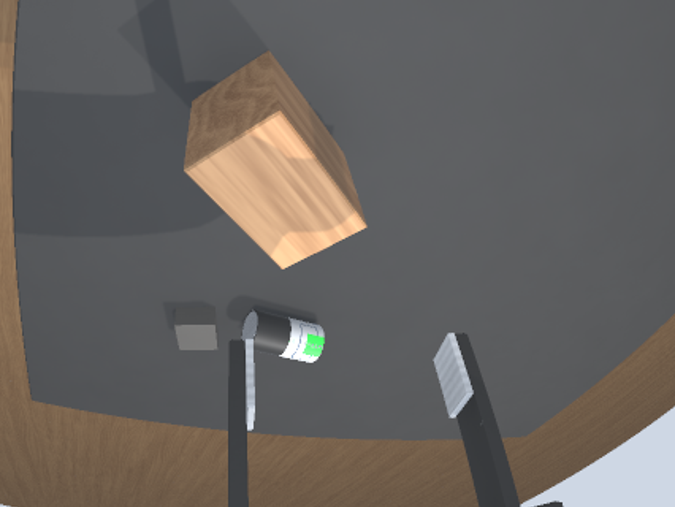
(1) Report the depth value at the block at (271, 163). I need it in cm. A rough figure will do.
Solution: 22 cm or so.
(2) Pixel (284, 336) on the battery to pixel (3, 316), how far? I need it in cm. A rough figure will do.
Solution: 163 cm
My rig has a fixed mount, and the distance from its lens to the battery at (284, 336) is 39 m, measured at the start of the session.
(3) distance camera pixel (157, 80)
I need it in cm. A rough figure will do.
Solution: Looks like 24 cm.
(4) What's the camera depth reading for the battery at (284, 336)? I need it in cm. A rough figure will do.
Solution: It looks closer to 39 cm, so I'd double-check that 39 m.
